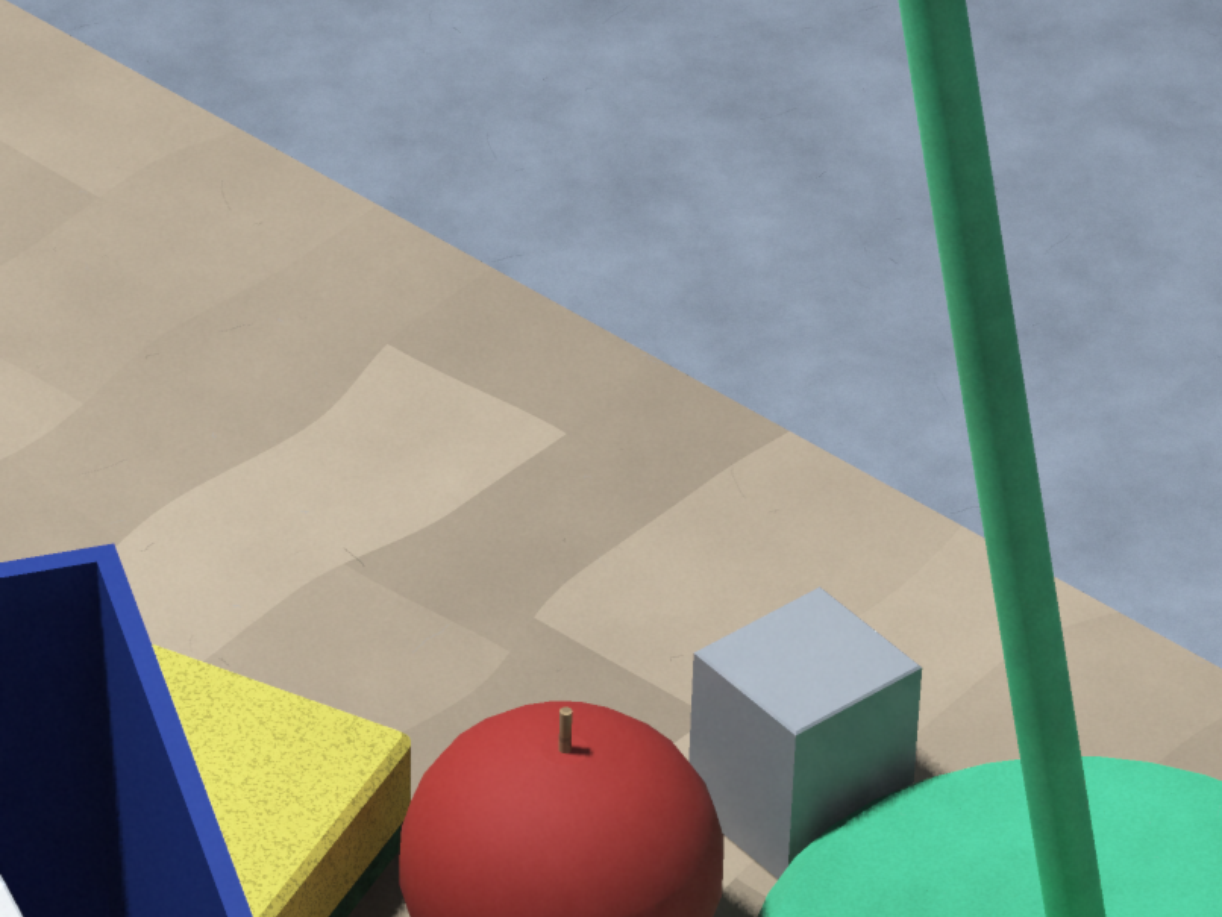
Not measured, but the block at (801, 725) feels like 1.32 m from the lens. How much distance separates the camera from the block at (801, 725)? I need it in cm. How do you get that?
True size ~ 5.1 cm
Edges: (707, 786), (899, 650)
Size in pixels = sqrt((899 - 707)**2 + (786 - 650)**2) = 235 px
Focal length ~ 6590 px
Distance from the camera = focal length * true size / size in pixels = 6590 * 5.1 / 235 = 143.0 cm
